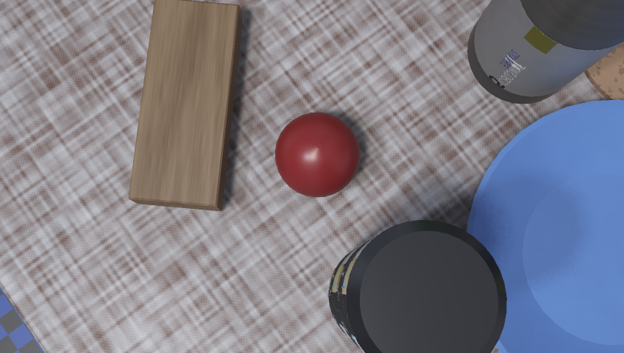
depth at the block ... 34 cm.
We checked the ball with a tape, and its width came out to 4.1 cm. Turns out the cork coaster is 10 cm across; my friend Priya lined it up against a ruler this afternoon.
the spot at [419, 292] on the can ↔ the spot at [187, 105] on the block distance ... 17.3 cm.
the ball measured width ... 4.1 cm.
